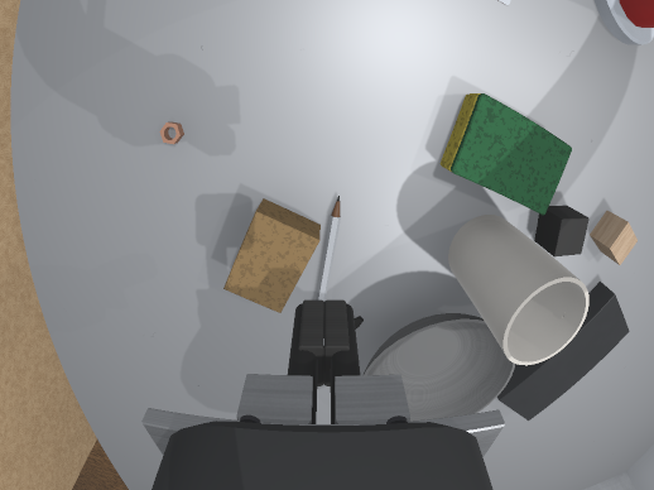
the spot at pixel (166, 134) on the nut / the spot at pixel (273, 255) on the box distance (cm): 12.9
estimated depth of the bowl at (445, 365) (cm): 33.1
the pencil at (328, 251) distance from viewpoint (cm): 26.9
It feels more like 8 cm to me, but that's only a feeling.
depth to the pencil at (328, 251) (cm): 26.9
